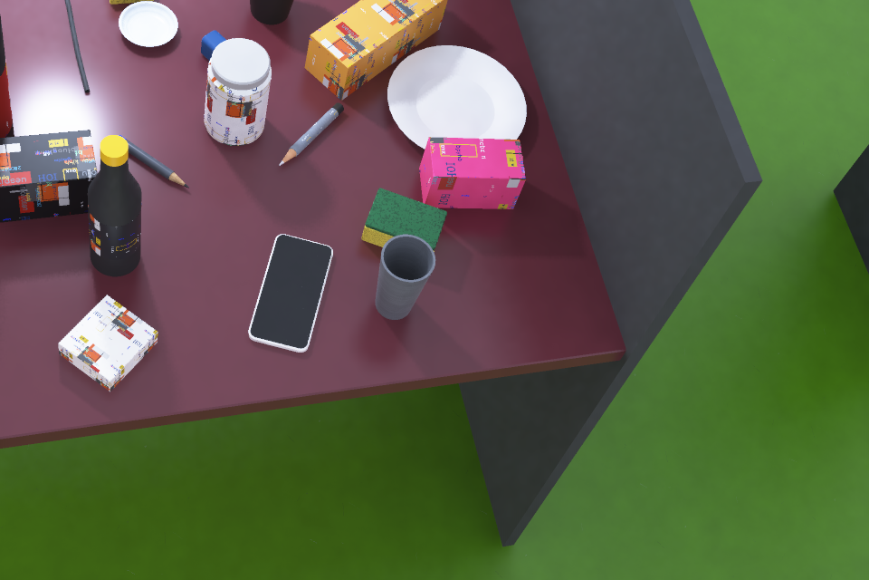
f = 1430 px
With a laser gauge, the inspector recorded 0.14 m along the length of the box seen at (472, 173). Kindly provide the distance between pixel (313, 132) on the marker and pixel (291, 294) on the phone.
0.25 m
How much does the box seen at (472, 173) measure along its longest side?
0.14 m
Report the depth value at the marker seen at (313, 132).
1.93 m
